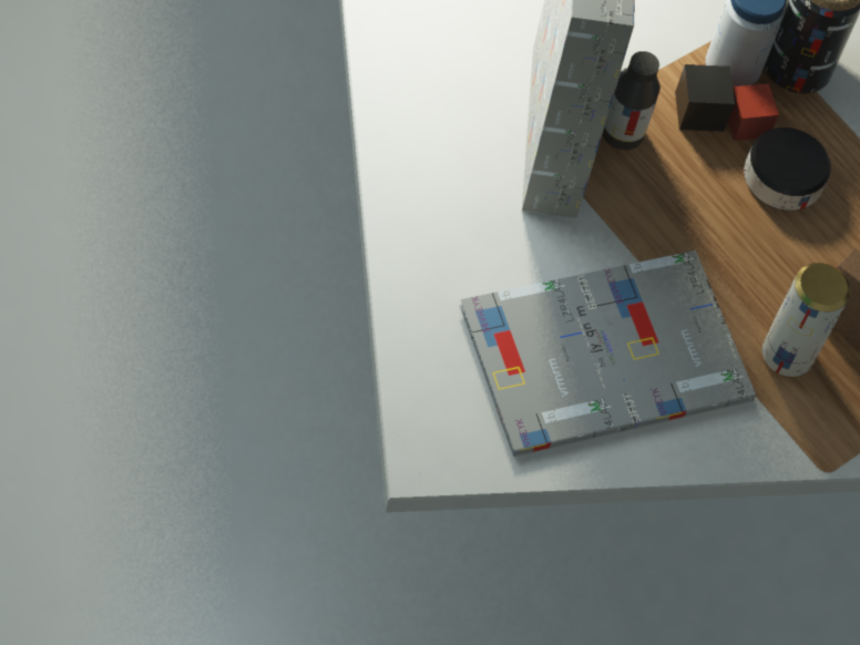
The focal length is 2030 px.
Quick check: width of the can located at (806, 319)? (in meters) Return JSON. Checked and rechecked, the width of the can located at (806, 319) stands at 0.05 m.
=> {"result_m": 0.05}
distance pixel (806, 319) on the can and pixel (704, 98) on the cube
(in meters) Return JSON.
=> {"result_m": 0.3}
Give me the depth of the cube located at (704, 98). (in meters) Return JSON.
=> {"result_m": 2}
